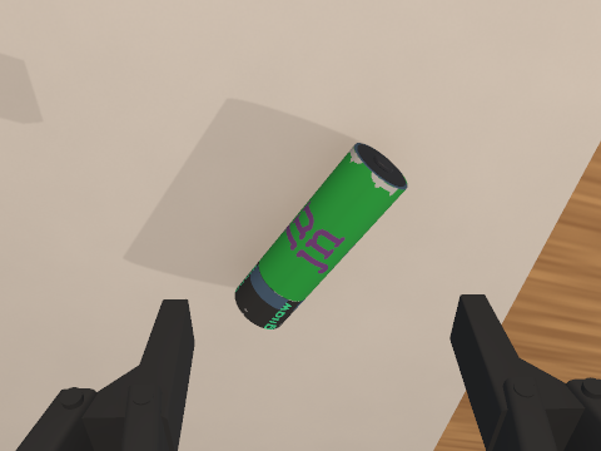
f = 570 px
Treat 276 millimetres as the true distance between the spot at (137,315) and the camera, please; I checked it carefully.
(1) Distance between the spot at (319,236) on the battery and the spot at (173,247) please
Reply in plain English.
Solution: Straight-line distance, the spot at (319,236) on the battery to the spot at (173,247): 71 millimetres.
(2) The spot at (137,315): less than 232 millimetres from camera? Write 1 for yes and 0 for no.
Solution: 0
